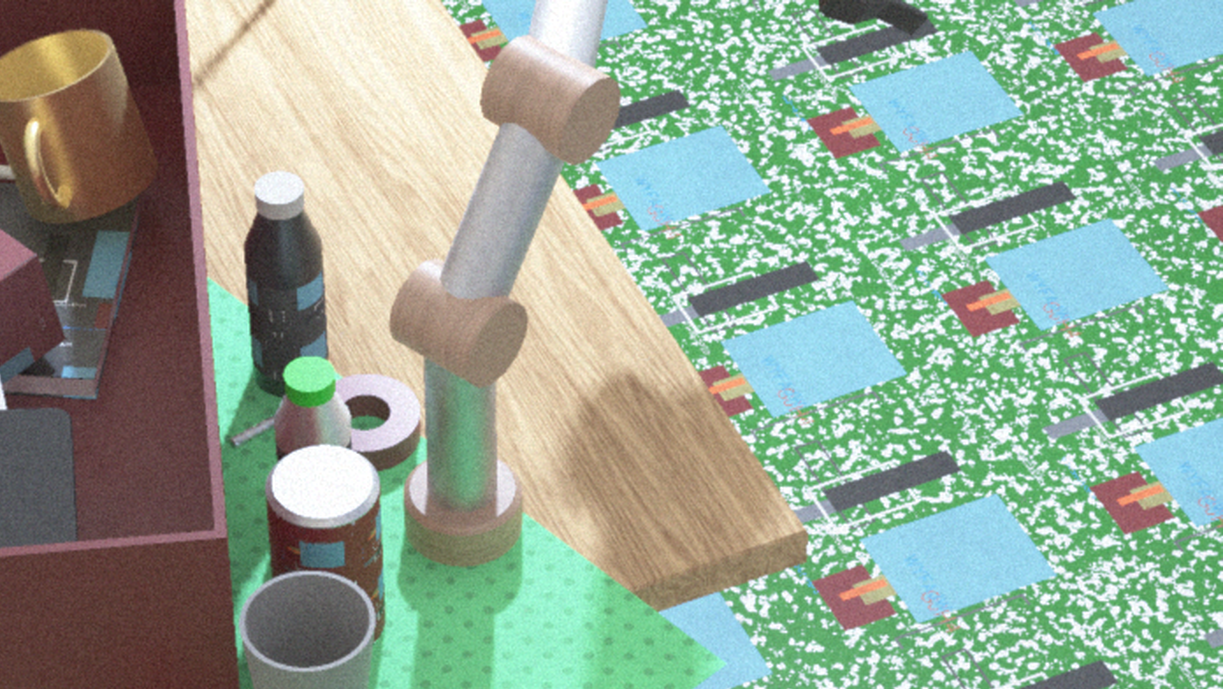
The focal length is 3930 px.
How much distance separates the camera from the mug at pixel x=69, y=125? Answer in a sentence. Relative to the camera, the mug at pixel x=69, y=125 sits at a depth of 2.5 m.
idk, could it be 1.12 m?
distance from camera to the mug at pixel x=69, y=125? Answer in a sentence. The distance from the camera to the mug at pixel x=69, y=125 is 2.5 m.
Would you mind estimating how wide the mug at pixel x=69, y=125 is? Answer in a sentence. For the mug at pixel x=69, y=125, the width is 0.09 m.
